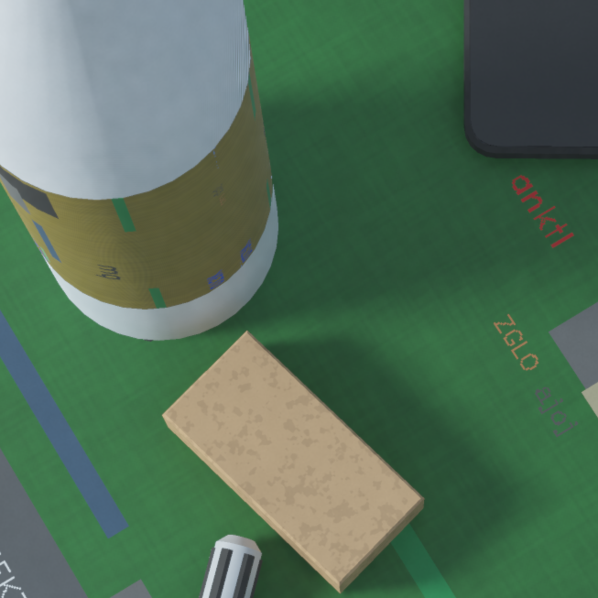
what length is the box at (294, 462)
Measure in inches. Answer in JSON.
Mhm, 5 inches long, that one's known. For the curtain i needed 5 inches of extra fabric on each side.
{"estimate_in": 5}
